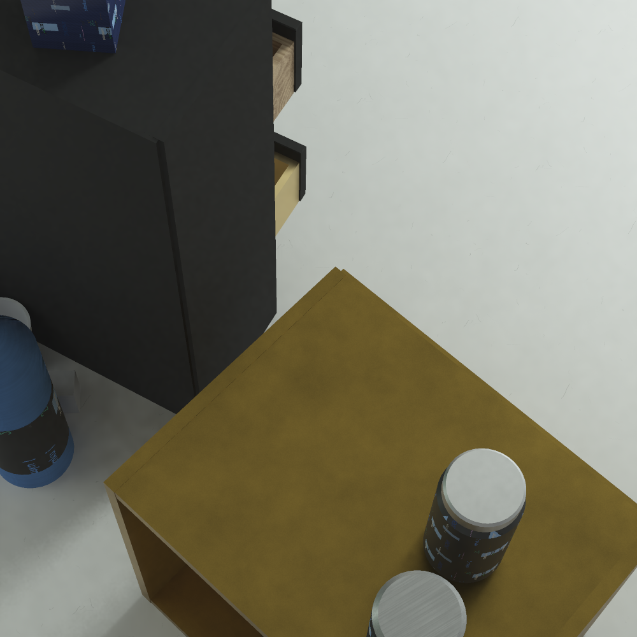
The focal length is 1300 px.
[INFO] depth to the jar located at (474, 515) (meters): 0.919
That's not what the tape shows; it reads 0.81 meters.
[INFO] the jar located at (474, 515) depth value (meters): 0.81
